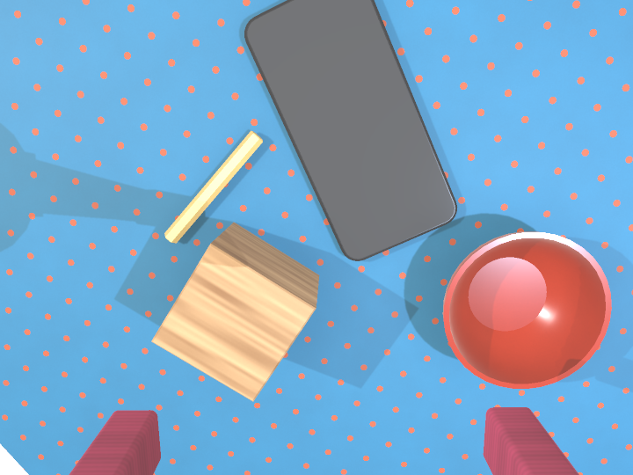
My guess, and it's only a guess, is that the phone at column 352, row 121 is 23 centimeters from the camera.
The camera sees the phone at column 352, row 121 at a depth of 28 centimeters.
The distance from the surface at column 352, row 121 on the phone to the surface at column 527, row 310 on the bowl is 15 centimeters.
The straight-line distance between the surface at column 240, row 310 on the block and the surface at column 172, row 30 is 16 centimeters.
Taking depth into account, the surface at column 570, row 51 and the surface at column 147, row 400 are 33 centimeters apart.
